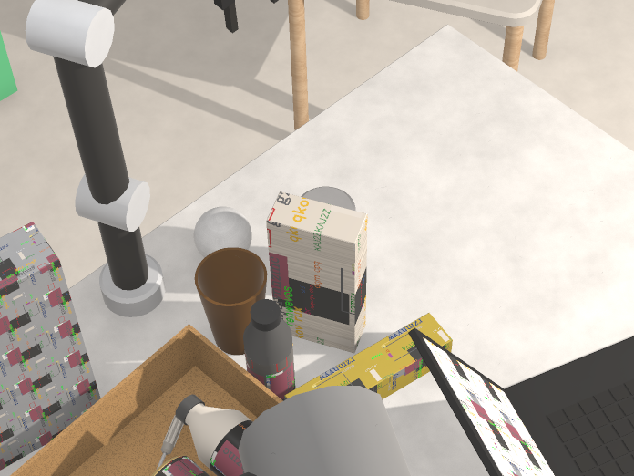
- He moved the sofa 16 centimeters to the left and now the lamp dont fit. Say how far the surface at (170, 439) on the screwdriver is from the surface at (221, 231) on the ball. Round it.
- 24 centimeters
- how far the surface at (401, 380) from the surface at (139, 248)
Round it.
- 32 centimeters
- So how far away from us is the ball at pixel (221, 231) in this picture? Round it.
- 146 centimeters
